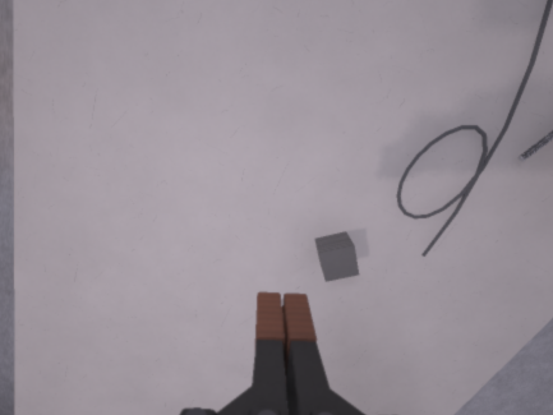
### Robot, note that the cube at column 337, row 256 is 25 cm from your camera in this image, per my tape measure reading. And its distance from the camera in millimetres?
That's given as 250 millimeters.

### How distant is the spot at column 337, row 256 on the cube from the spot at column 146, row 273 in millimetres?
It comes to 191 millimeters.

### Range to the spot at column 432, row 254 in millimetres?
That's 286 millimeters.

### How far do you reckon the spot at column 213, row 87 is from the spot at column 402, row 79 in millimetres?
I get 142 millimeters.

